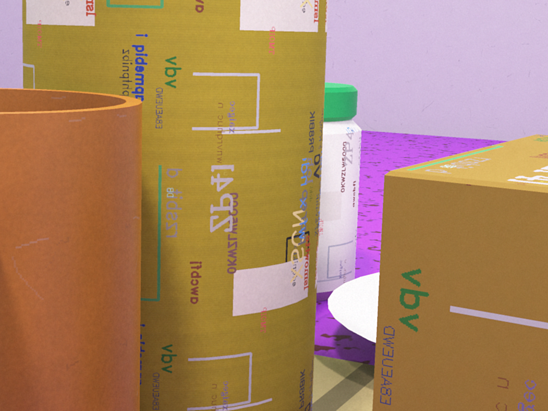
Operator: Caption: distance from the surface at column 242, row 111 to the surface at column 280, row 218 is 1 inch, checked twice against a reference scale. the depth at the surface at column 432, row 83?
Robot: around 43 inches
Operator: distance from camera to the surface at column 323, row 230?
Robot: around 16 inches
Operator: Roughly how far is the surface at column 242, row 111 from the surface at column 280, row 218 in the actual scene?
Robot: 1 inch
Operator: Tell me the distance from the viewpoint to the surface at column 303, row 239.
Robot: around 9 inches
